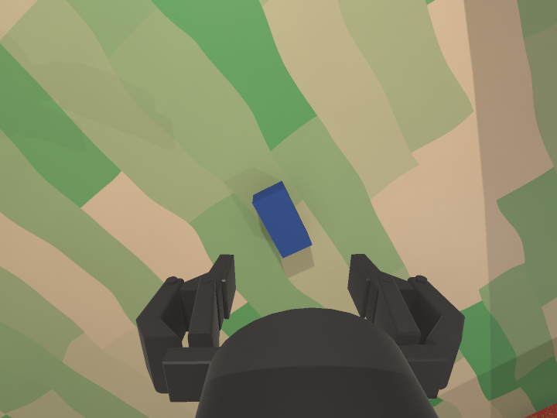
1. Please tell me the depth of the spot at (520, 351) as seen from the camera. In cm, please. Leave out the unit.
34.7
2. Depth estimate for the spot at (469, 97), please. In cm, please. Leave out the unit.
22.8
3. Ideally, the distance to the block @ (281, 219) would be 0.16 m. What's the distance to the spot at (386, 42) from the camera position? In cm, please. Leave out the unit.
20.8
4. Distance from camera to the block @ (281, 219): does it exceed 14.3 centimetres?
yep
